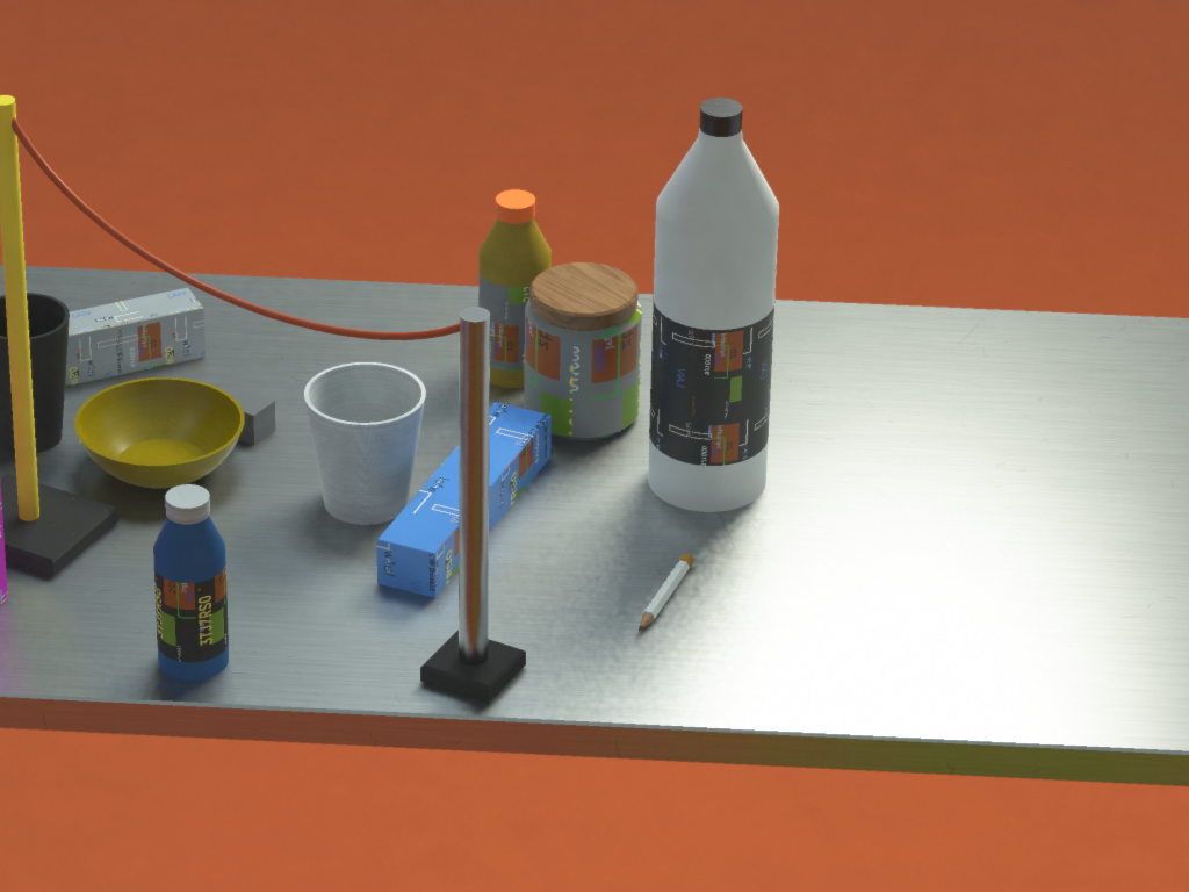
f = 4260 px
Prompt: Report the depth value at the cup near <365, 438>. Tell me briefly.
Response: Along the camera's viewing axis, the cup near <365, 438> is 3.06 metres out.

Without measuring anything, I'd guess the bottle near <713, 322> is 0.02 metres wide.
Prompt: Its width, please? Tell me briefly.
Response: The bottle near <713, 322> has a width of 0.09 metres.

